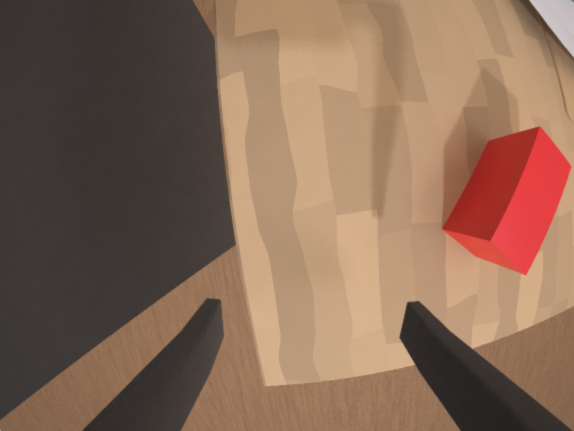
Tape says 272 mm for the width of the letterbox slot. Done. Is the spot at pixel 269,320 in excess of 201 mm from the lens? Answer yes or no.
no

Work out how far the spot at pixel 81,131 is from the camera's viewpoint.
Roughly 247 mm.

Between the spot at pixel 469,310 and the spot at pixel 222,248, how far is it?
667 mm

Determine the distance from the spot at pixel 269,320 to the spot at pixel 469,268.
Roughly 117 mm in a straight line.

